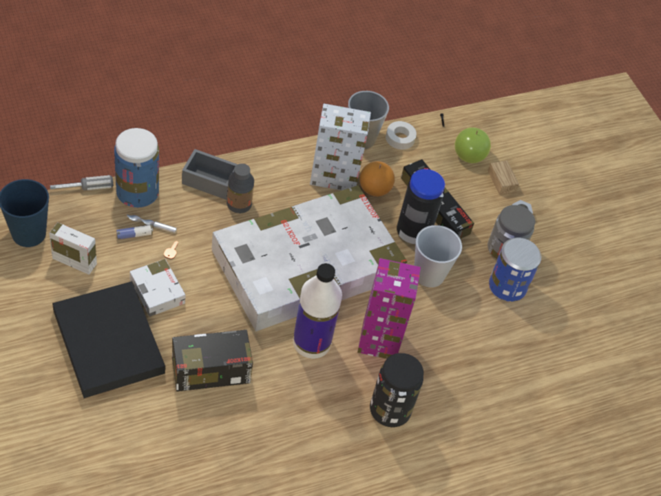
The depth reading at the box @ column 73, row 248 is 2.03 m.
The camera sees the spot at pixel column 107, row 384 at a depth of 1.92 m.
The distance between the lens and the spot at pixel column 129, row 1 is 3.57 m.
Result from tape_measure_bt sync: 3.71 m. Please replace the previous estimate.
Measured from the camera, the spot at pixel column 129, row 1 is 3.71 m away.
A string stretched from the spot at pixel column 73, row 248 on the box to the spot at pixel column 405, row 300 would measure 0.62 m.
